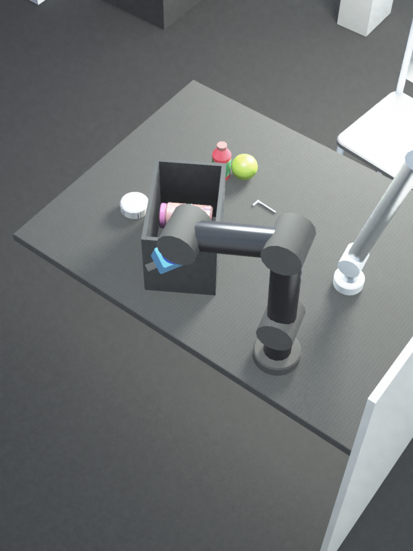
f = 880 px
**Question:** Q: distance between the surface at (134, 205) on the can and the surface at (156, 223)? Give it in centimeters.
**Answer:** About 12 centimetres.

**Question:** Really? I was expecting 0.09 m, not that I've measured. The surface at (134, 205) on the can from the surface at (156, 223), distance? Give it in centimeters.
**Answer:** Roughly 12 centimetres.

